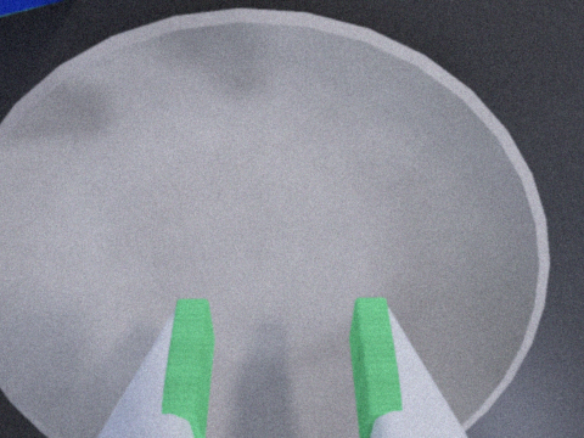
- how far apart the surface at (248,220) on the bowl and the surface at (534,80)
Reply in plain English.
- Approximately 4 in.
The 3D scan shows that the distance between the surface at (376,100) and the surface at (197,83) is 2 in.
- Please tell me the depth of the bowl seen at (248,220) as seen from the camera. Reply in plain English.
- The depth is 7.3 in.
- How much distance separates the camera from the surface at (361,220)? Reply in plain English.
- The camera is 7.3 in from the surface at (361,220).
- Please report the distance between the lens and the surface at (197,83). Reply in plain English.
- 5.9 in from the camera.
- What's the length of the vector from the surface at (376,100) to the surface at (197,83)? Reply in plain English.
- Straight line: 2 in.
